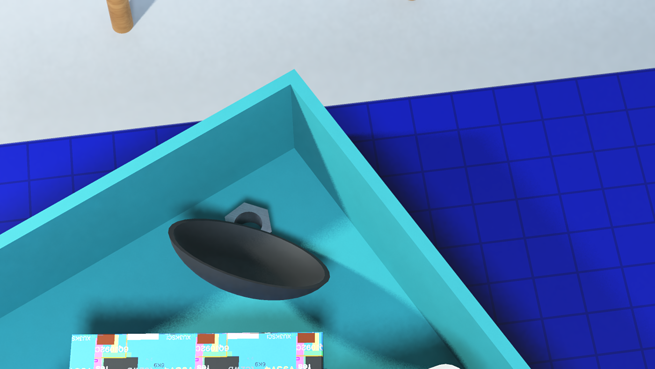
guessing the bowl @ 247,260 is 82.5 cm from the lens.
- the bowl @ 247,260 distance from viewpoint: 92.7 cm
